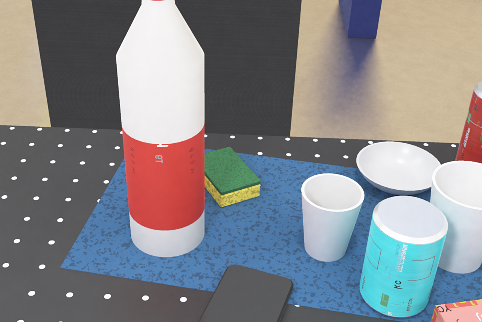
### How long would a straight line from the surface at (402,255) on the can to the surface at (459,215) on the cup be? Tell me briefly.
10 centimetres or so.

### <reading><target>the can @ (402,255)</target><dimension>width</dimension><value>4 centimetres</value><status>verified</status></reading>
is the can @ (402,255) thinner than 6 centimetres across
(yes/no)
Yes

